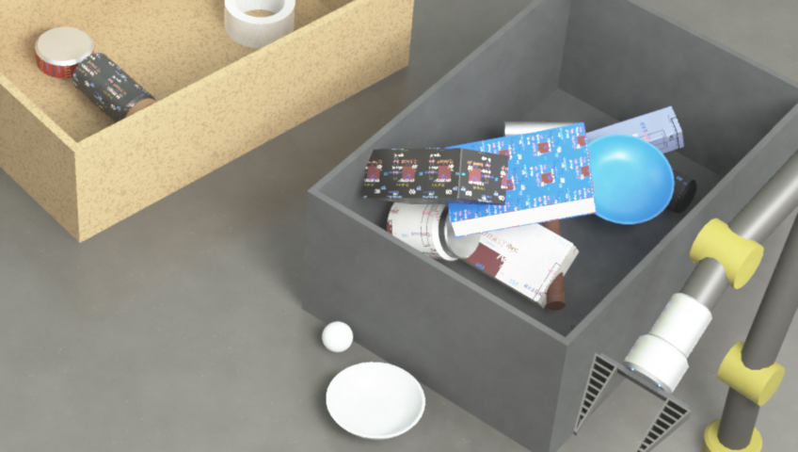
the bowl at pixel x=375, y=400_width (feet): 0.4
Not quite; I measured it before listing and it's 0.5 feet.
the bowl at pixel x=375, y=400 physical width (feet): 0.5
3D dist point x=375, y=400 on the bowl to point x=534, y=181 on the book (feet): 1.4
